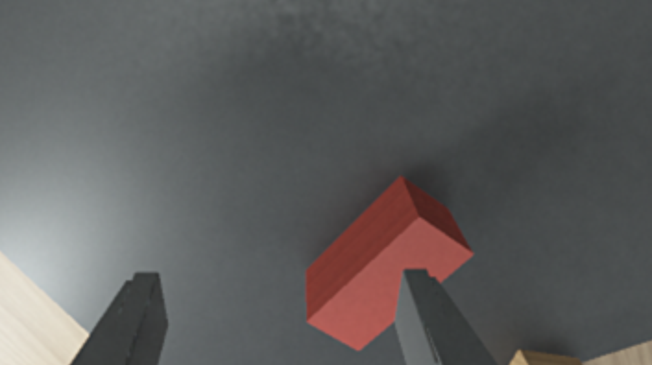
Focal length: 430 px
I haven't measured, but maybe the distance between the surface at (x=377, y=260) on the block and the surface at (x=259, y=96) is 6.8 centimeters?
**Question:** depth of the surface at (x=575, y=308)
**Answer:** 23.2 centimeters

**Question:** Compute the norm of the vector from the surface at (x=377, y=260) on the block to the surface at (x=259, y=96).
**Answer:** 7.7 centimeters

